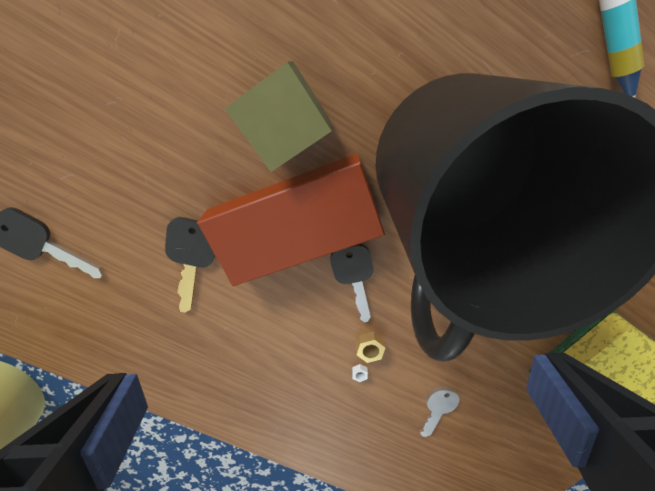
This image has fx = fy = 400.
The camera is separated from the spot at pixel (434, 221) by 215 mm.
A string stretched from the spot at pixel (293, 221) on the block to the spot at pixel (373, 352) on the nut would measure 108 mm.
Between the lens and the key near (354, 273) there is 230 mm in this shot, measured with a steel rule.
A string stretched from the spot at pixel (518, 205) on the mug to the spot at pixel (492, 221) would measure 15 mm.
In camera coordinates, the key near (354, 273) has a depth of 230 mm.
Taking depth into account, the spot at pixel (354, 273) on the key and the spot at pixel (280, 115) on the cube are 101 mm apart.
